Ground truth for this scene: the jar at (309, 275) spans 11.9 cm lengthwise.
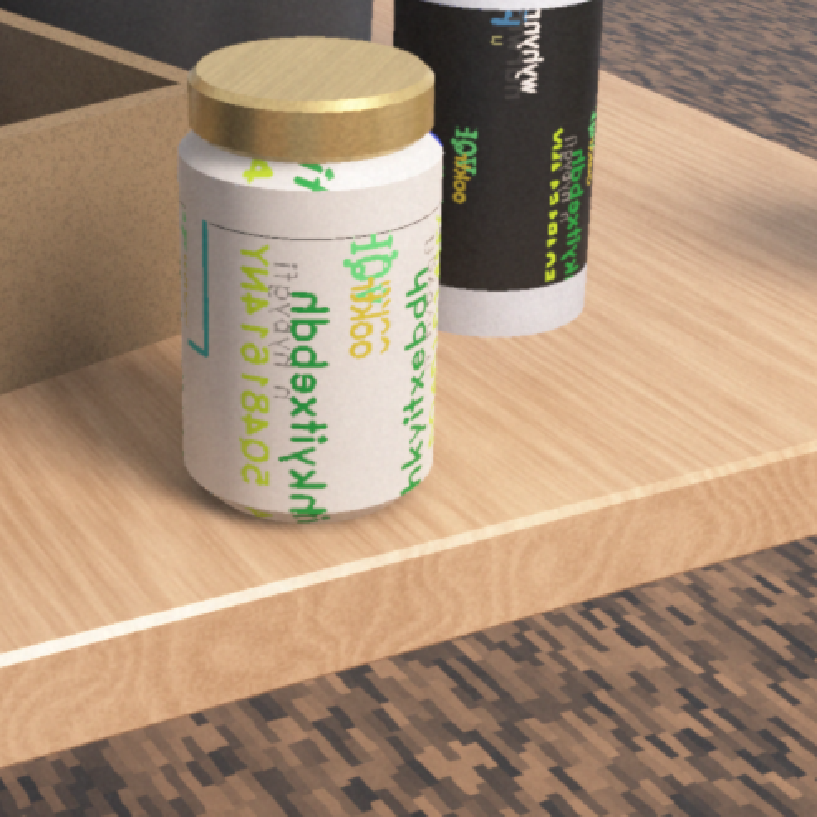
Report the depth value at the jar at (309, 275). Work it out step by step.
Physical size = 11.9 cm (given)
Opposite edges: (309, 38), (309, 522)
Size in the image = 522 - 38 = 484 px
Focal length: about 2020 px
Distance = focal length * physical size / size in the image = 2020 * 11.9 / 484 = 49.7 cm
